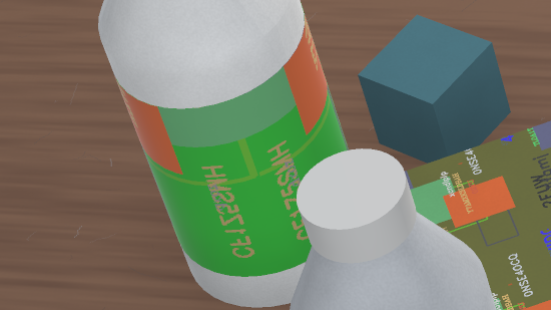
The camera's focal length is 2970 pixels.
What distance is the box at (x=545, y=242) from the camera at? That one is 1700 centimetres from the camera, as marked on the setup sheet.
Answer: 1700 centimetres can't be right. It looks like about 92.1 centimetres.
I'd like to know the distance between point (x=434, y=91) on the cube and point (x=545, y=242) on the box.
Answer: about 8.3 centimetres
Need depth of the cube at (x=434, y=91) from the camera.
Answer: about 98.1 centimetres
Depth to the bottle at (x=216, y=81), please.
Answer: about 90.8 centimetres
